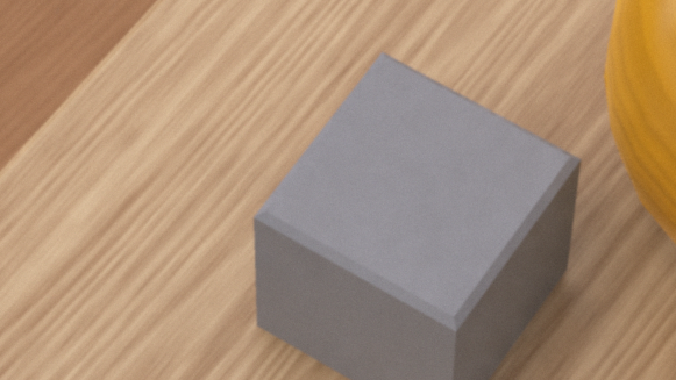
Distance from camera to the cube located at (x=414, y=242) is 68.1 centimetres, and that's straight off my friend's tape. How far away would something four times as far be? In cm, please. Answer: 272.4 cm
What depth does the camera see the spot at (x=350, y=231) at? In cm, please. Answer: 68.2 cm
